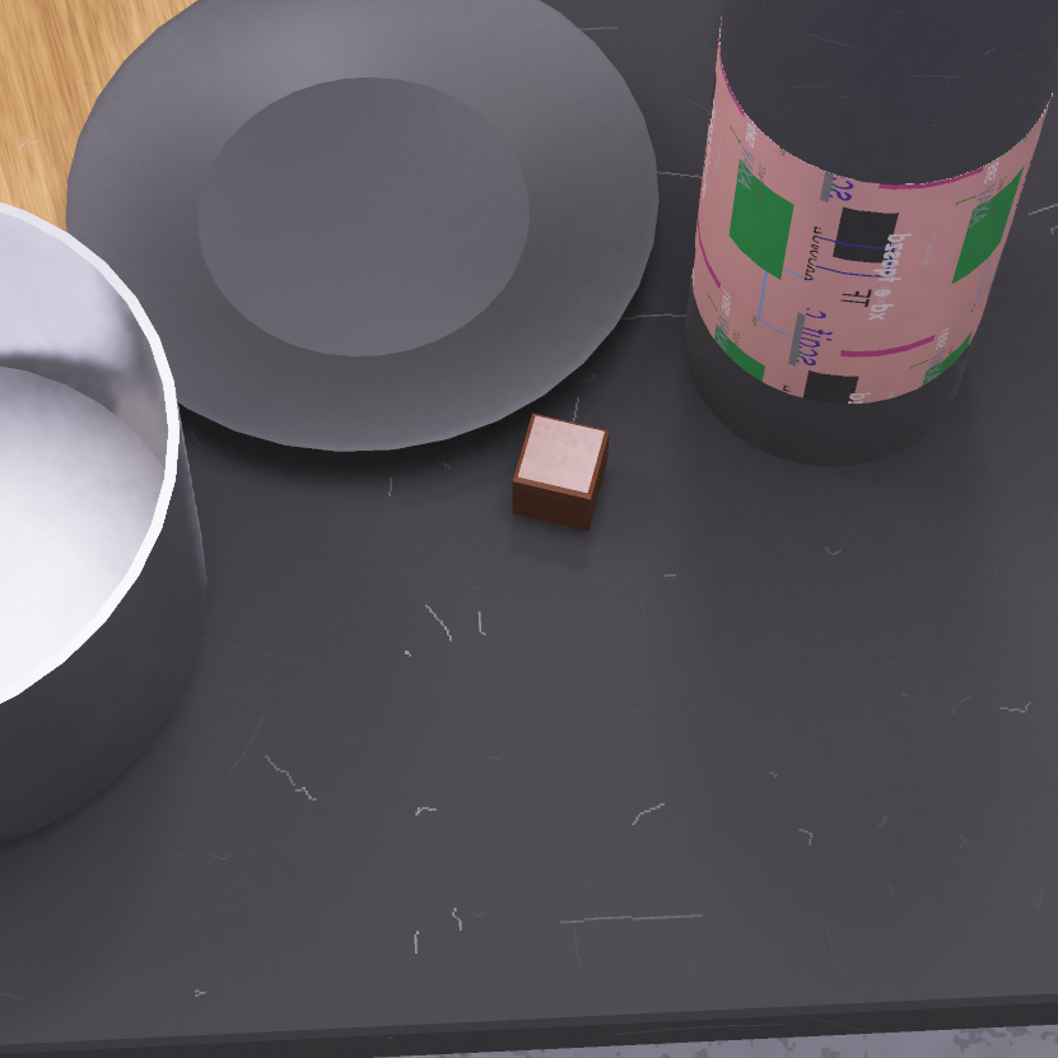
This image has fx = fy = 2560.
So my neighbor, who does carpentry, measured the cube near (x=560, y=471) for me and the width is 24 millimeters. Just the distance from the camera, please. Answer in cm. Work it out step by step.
True size ≈ 2.4 cm (from the question)
Edge pixels: (518, 462), (601, 481)
Size in the image = √((601 - 518)² + (481 - 462)²) = 85 px
Distance = focal length × true size / size in the image = 2560 × 2.4 / 85 = 72.3 cm
